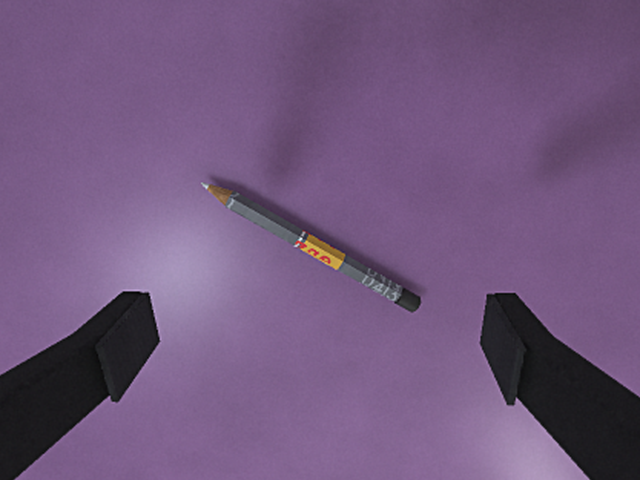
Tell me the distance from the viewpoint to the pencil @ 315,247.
Approx. 17.3cm.
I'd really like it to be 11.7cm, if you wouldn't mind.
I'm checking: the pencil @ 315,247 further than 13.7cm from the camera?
Yes.
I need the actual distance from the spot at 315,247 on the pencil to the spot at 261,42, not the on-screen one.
Approx. 7.9cm.
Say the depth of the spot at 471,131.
Approx. 16.1cm.
